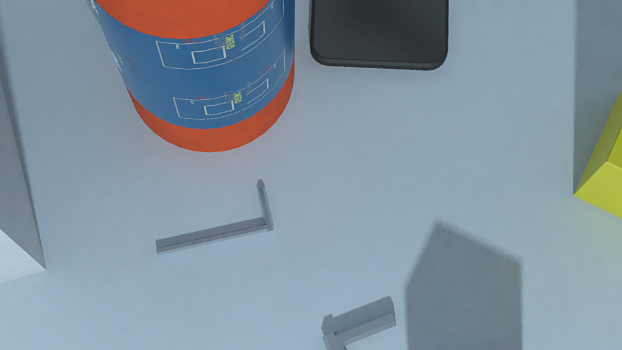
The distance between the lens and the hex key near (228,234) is 576 millimetres.
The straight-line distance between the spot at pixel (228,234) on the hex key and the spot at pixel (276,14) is 147 millimetres.
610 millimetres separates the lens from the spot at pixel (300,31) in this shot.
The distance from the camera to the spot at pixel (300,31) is 610 millimetres.
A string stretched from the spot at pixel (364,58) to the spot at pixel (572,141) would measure 116 millimetres.
